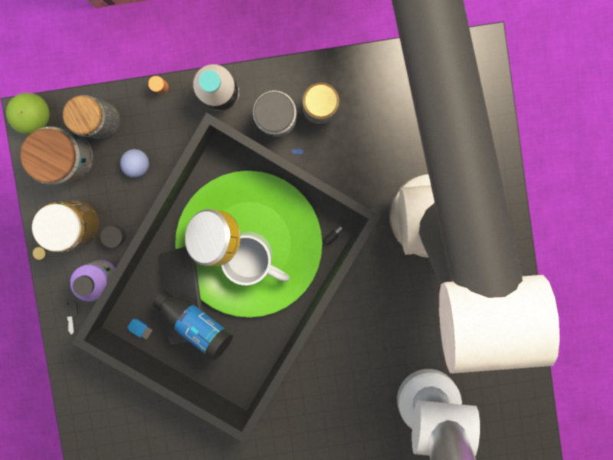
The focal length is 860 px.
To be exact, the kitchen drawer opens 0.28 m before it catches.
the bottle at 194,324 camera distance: 1.3 m
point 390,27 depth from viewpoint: 2.3 m
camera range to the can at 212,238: 1.3 m
